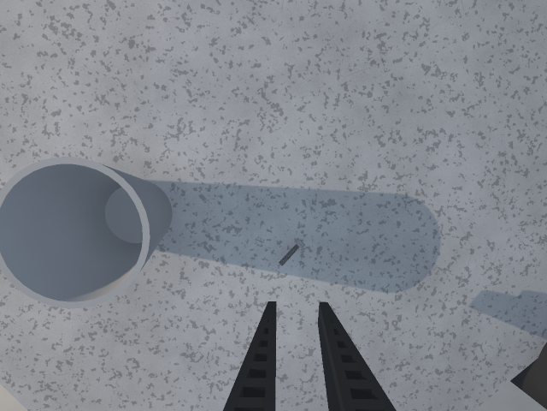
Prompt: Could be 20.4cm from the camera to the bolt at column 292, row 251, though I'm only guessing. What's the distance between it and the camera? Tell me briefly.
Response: It's about 21.7cm away.

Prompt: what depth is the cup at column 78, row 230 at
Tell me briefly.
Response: Estimated at 17.8cm.

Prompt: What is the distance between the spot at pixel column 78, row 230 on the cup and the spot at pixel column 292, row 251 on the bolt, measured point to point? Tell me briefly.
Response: Looks like 13.4cm.

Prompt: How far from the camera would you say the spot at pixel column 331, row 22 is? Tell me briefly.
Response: It's about 21cm away.

